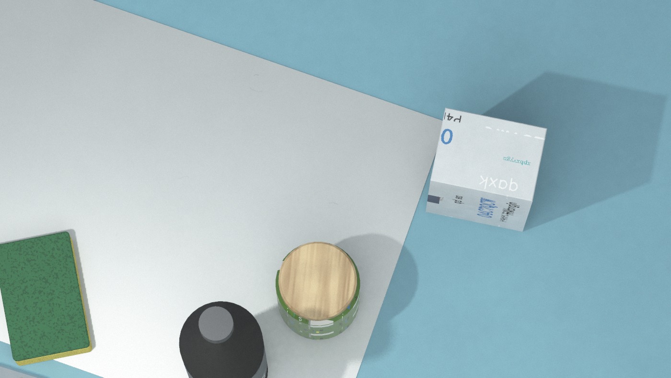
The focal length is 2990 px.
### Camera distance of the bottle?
In camera coordinates, the bottle has a depth of 261 cm.

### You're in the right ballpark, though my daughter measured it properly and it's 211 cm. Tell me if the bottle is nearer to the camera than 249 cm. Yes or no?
yes

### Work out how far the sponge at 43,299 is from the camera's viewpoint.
The sponge at 43,299 has a depth from the camera of 231 cm.

